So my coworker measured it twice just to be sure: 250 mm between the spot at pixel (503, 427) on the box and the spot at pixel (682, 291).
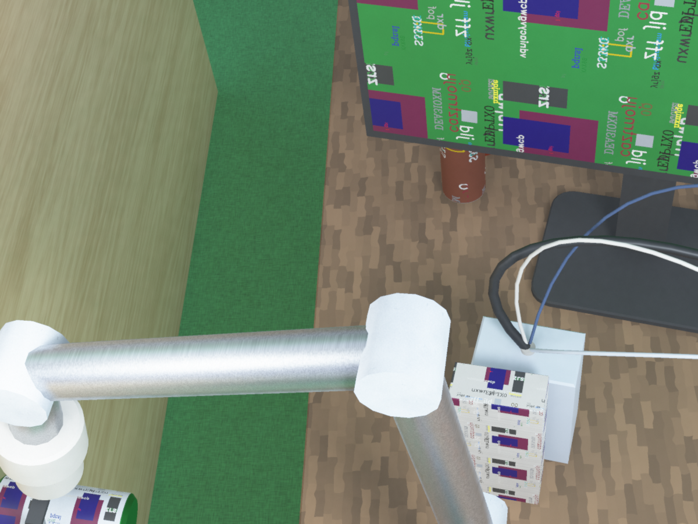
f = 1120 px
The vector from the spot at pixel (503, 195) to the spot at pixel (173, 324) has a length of 603 mm.
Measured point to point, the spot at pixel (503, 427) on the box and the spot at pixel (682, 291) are 250 mm apart.
